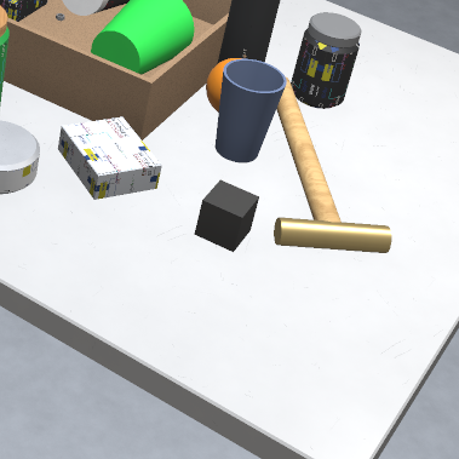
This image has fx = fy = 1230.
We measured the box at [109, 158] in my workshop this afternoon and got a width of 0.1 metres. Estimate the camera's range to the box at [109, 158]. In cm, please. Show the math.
Actual size = 10.0 cm, as given
Endpoints: (69, 164), (148, 150)
Size in pixels = √((148 − 69)² + (164 − 150)²) = 80 px
Depth = focal length × actual size ÷ size in pixels = 1230 × 10.0 ÷ 80 = 153.8 cm
